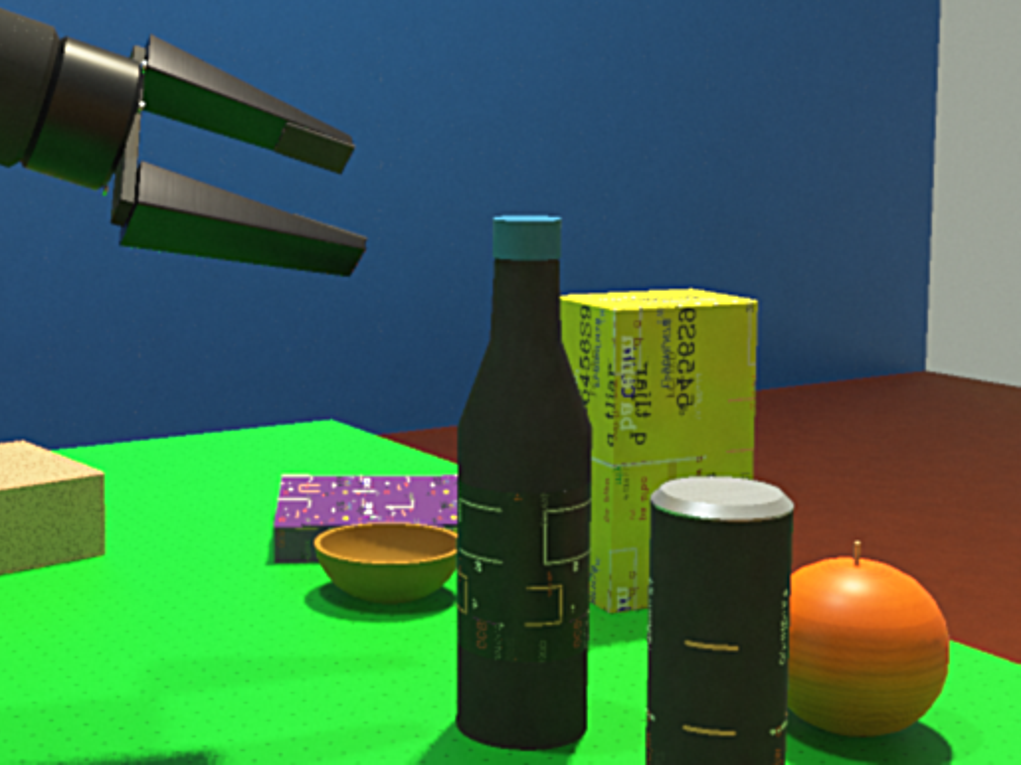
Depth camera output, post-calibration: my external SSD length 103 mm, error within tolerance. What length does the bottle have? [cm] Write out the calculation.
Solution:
Depth ≈ 65.6 cm
Edge pixels: (521, 750), (527, 216)
Apparent size = √((527 - 521)² + (750 - 216)²) = 534 px
Focal length ≈ 1510 px
True size = depth · apparent size / focal length = 65.6 · 534 / 1510 = 23.2 cm
